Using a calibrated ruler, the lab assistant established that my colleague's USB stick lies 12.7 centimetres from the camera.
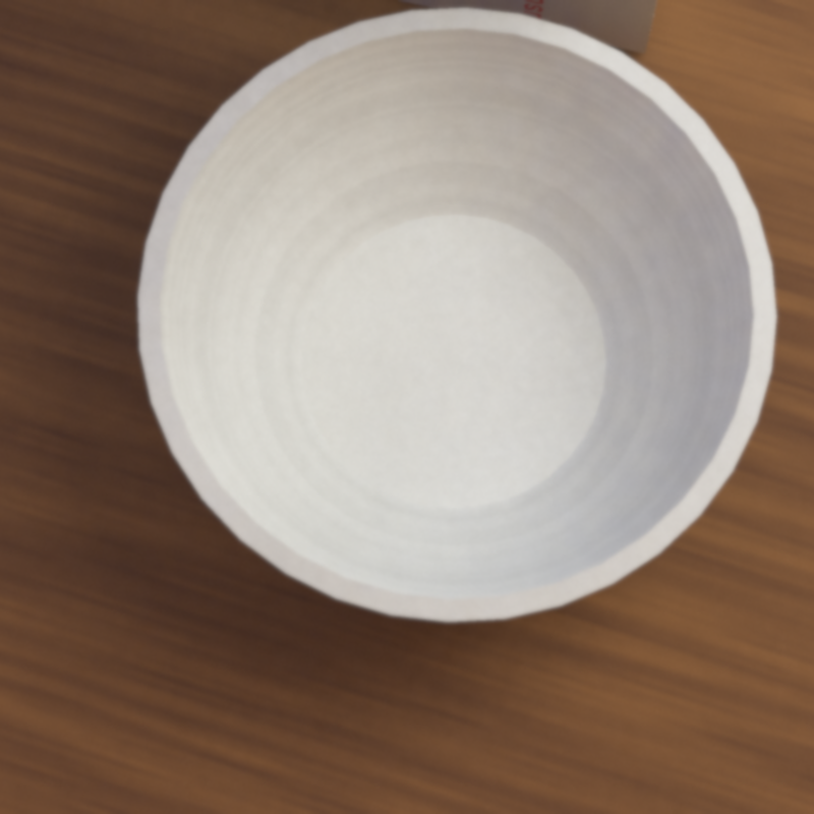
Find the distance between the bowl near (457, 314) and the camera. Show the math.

Physical span ≈ 8.6 cm
Edge pixels: (174, 173), (739, 455)
Span in the image = √((739 − 174)² + (455 − 173)²) = 631 px
Focal length ≈ 2890 px
Depth = focal length × physical span / span in the image = 2890 × 8.6 / 631 = 39.4 cm
